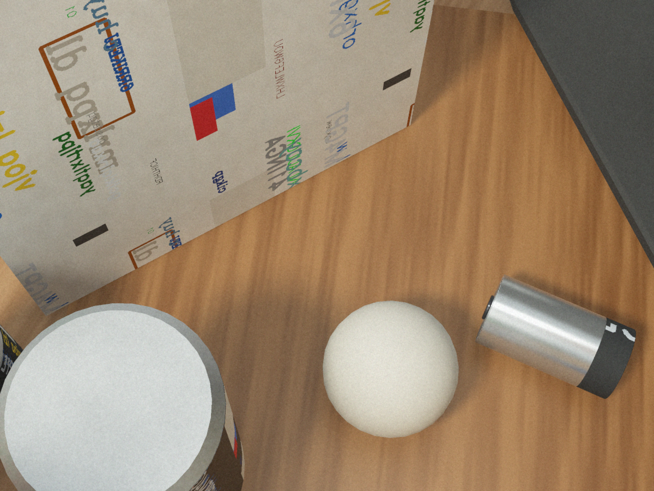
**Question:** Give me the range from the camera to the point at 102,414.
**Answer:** about 11.7in

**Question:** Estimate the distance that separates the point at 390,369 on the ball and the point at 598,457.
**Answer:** about 4.4in

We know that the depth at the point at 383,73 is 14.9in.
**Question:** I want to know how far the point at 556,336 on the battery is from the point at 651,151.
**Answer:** about 4.4in

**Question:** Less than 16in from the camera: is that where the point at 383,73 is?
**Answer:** yep

